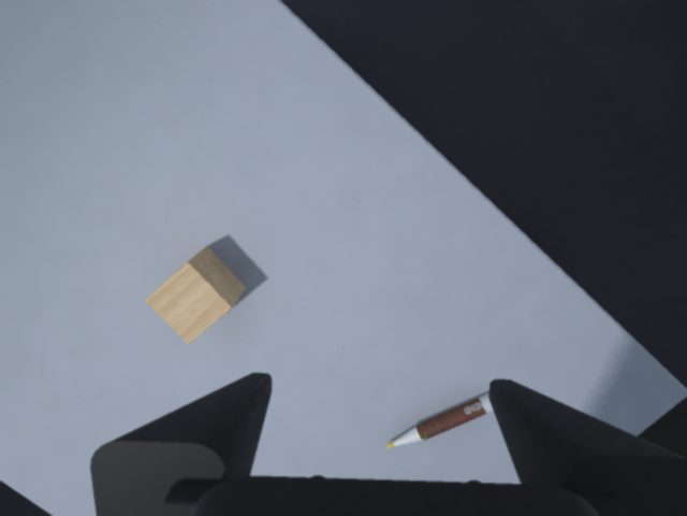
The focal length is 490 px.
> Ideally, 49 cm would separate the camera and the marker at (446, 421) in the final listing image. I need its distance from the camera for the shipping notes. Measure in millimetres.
452 mm.
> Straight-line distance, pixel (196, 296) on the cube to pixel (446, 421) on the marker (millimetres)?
250 mm.
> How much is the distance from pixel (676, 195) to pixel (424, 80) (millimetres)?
732 mm.
